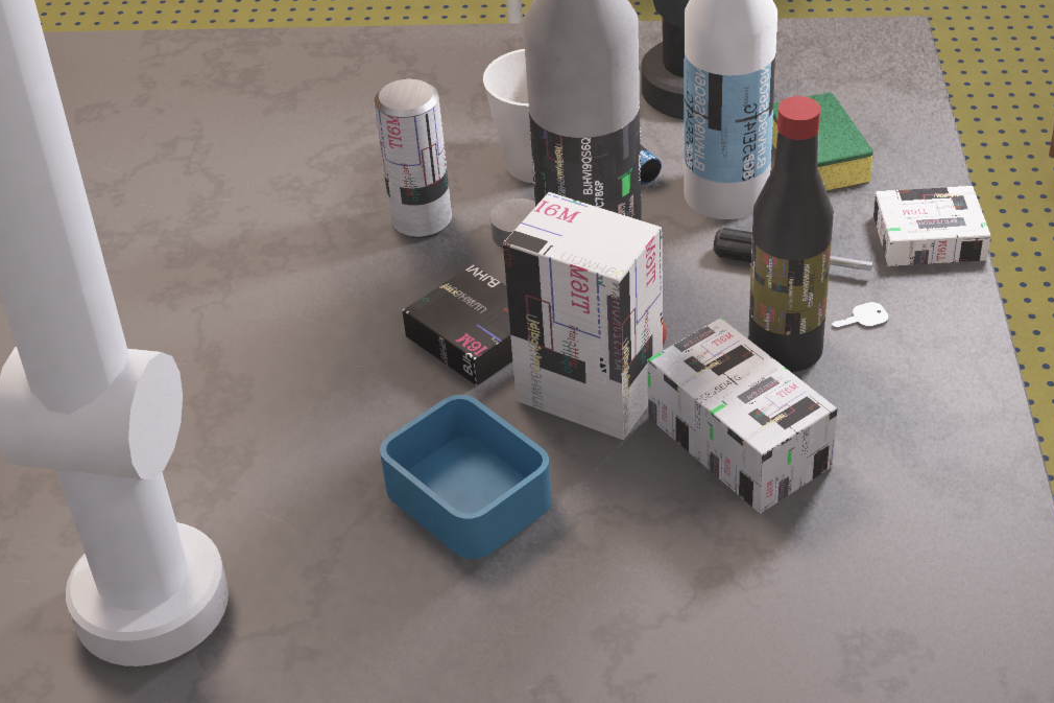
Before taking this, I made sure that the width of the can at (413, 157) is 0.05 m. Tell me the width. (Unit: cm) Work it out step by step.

Real span = 5.0 cm (your figure)
No estimate is needed, so the answer is 5.0 cm.
